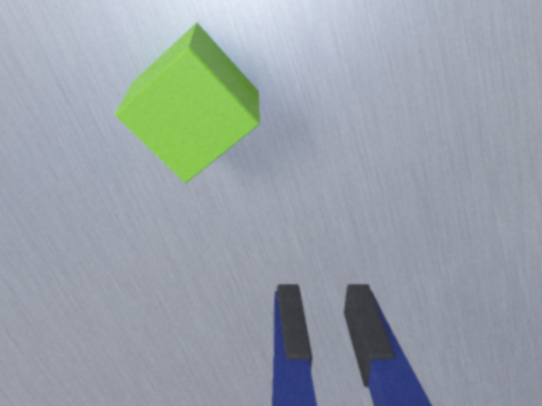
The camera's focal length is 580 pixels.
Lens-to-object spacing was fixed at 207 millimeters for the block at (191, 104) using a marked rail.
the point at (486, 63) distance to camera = 243 millimeters.
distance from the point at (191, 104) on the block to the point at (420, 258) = 146 millimeters.
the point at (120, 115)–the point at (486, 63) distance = 148 millimeters.
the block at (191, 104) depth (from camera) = 207 millimeters.
